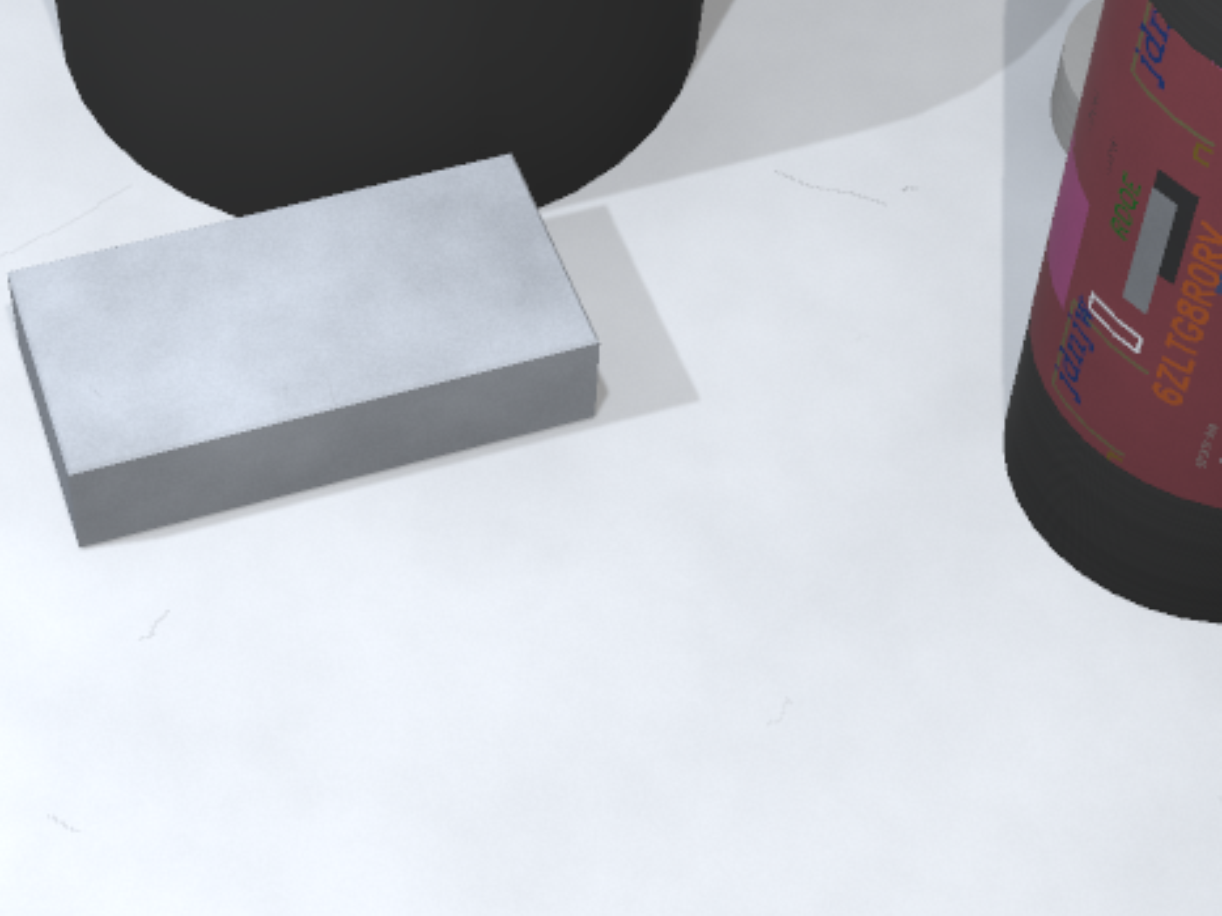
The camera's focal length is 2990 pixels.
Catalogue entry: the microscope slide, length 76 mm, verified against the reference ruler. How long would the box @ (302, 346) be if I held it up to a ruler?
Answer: 121 mm.
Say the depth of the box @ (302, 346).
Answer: 659 mm.
